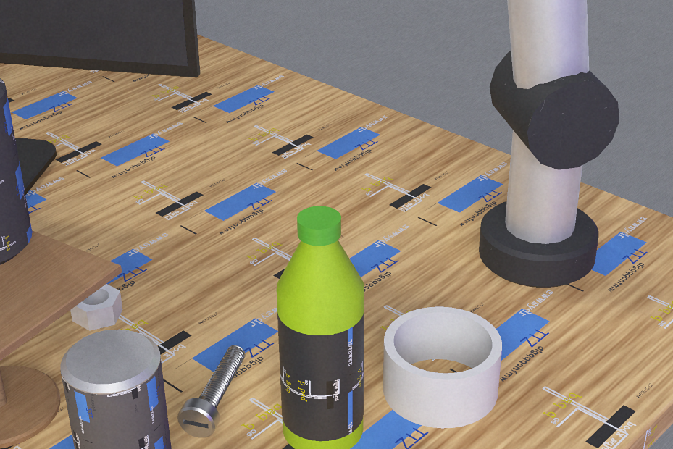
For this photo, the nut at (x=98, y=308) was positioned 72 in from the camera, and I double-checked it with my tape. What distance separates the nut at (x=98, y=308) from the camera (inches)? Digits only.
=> 72
